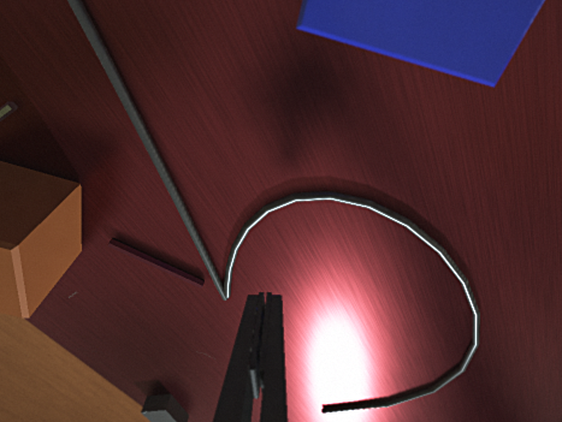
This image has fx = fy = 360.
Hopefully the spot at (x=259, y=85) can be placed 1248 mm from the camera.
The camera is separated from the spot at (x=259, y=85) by 112 mm.
